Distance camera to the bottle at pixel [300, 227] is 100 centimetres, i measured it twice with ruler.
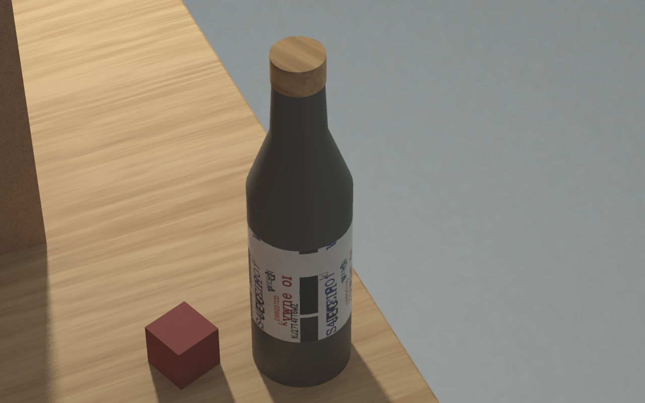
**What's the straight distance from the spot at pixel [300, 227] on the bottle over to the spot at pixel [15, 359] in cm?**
Straight line: 21.5 centimetres.

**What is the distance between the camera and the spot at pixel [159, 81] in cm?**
That's 129 centimetres.

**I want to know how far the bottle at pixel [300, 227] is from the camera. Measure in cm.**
That's given as 100 centimetres.

